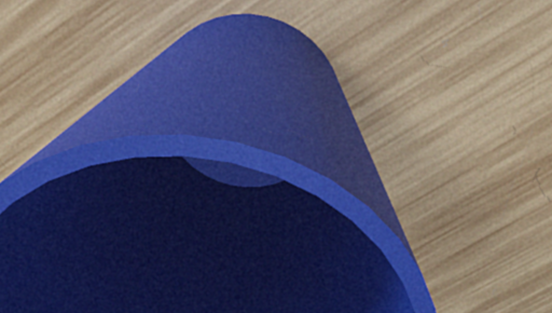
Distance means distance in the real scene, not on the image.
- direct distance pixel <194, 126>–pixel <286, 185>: 11.6 centimeters
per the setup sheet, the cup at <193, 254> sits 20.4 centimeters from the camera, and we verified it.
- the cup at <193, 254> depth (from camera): 20.4 centimeters
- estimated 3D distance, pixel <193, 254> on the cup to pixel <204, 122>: 10 centimeters
